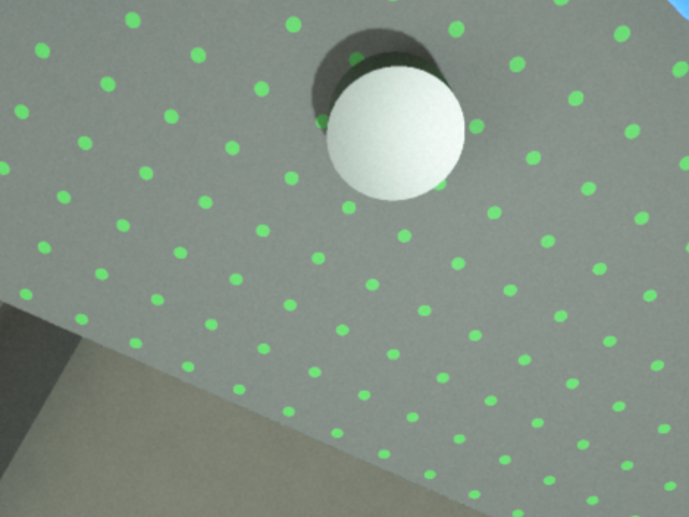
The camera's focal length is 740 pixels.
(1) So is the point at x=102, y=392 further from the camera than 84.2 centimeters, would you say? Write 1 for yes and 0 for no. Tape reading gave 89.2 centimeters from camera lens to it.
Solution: 1
